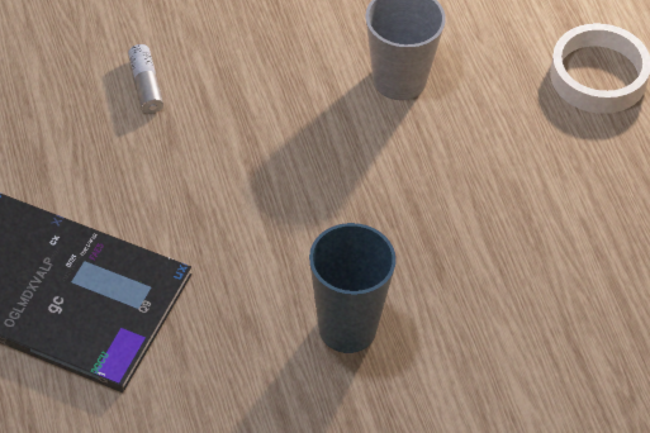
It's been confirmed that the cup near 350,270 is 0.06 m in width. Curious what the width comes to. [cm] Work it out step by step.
True size ~ 6.0 cm (from the question)
So the width is 6.0 cm.
